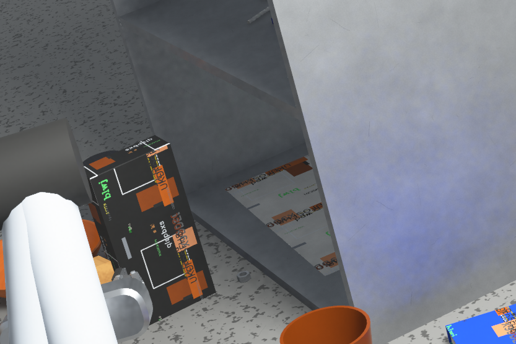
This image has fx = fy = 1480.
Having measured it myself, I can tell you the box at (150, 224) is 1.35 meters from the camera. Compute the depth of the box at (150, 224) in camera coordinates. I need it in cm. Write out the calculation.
Distance: about 135.0 cm (as stated)
Answer: 135.0 cm
